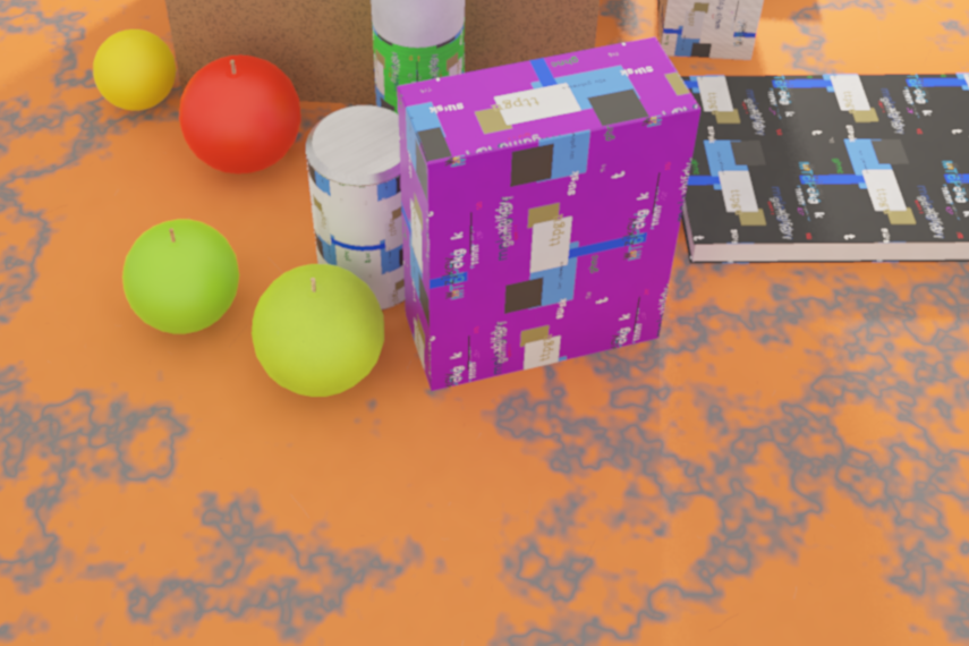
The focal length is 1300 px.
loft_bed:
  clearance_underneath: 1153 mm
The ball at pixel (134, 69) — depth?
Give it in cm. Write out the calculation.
True size ≈ 5.7 cm
Opposite edges: (105, 41), (162, 98)
Size in the image = √((162 − 105)² + (98 − 41)²) = 81 px
Depth = focal length × true size / size in the image = 1300 × 5.7 / 81 = 91.5 cm
